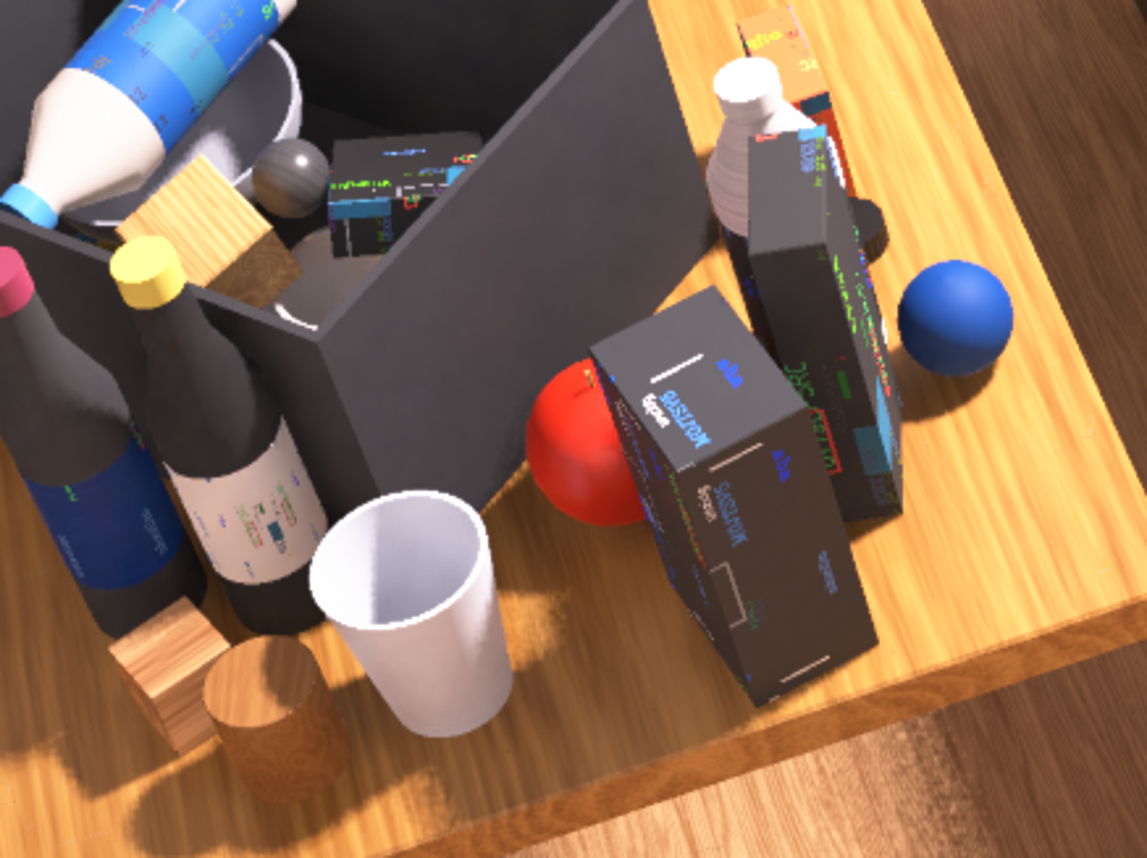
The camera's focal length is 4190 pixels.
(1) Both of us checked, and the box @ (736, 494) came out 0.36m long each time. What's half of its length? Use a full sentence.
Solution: Going by the figure you gave, it's 0.18m.
